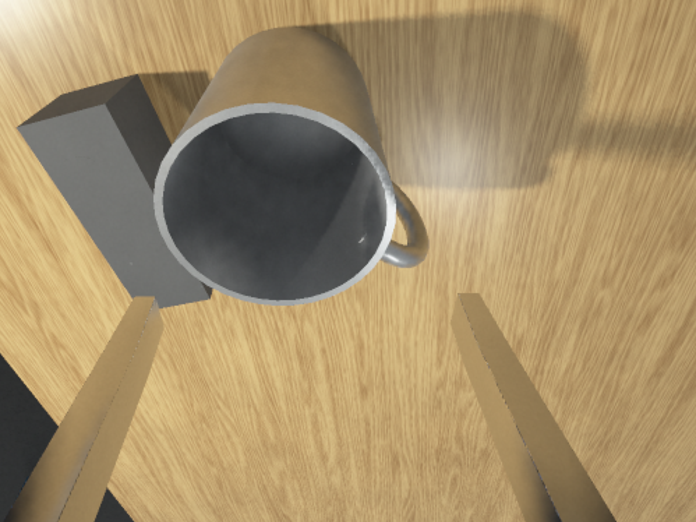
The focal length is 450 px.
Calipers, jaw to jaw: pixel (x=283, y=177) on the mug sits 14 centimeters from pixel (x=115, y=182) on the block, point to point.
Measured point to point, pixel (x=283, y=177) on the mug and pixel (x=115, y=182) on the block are 14 centimeters apart.
